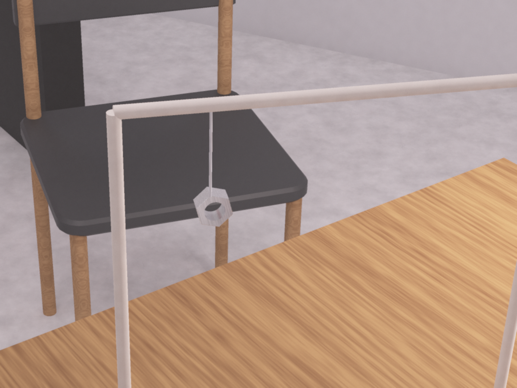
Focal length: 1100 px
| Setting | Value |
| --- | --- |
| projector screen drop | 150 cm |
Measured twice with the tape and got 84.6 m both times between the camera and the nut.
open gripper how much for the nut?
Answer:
About 2.5 cm
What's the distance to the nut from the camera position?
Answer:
That 84.6 m doesn't fit this picture. I'd estimate 84.6 cm.
